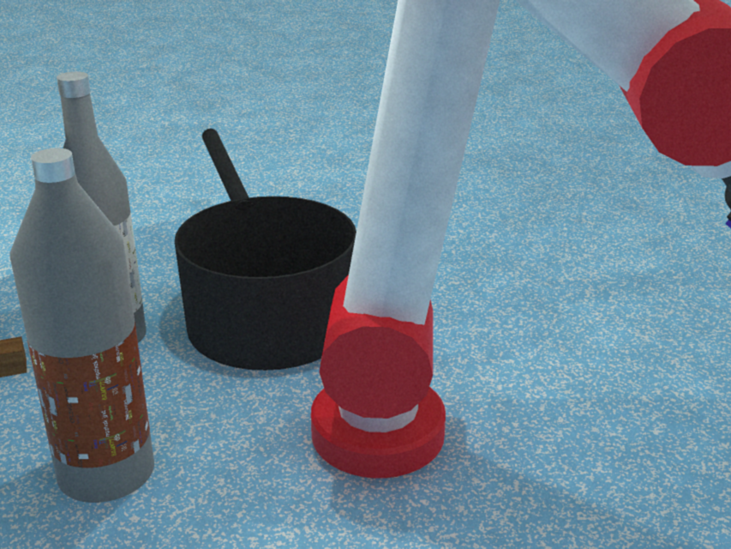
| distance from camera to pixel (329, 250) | 1118 mm. |
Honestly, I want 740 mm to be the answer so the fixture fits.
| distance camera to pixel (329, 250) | 1118 mm. |
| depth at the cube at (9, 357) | 983 mm. |
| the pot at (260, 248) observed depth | 1146 mm. |
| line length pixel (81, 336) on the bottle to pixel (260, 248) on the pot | 421 mm. |
